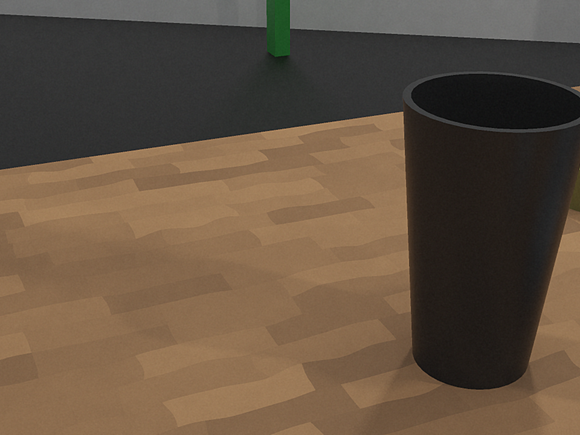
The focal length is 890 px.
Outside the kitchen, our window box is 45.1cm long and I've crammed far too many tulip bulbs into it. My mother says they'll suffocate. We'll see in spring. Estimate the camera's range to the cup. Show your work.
Actual size ~ 5.6 cm
Edge pixels: (408, 230), (563, 230)
Apparent size = 563 - 408 = 155 px
Depth = focal length * actual size / apparent size = 890 * 5.6 / 155 = 32.2 cm
